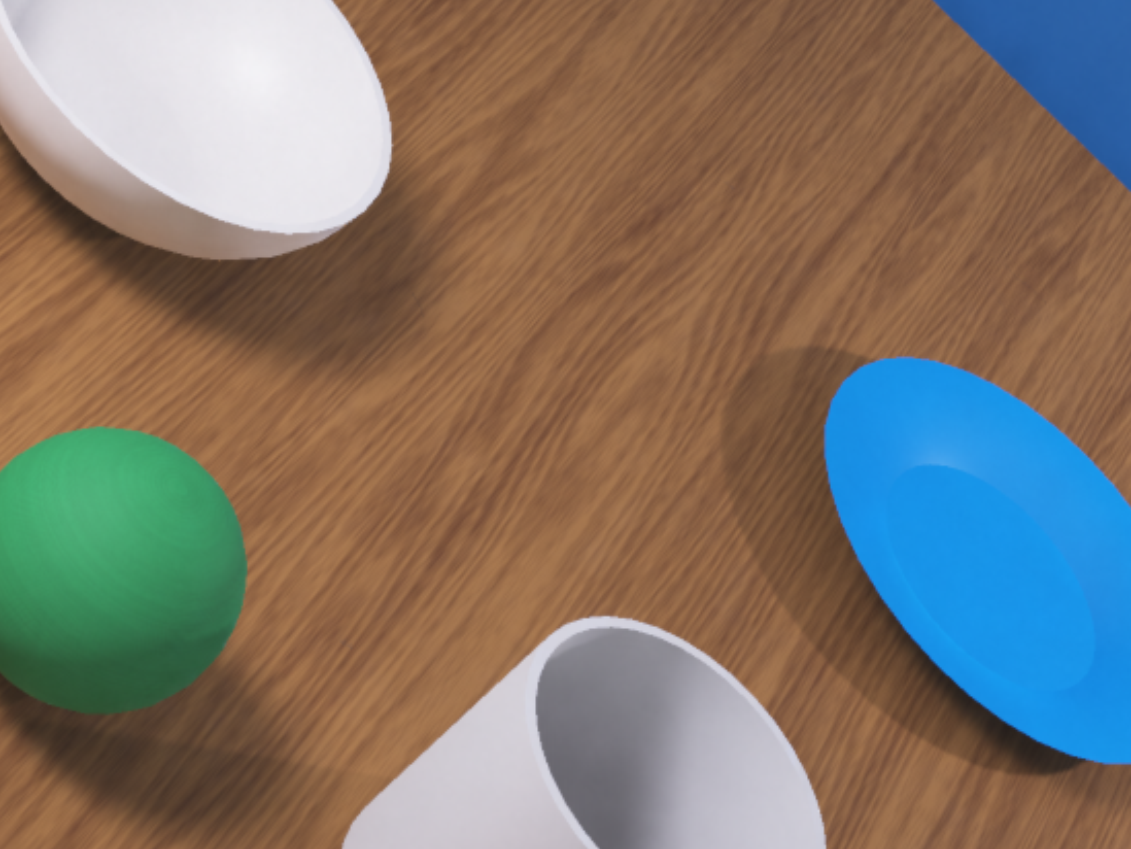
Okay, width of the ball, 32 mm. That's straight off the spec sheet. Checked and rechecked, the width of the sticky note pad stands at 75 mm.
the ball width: 32 mm
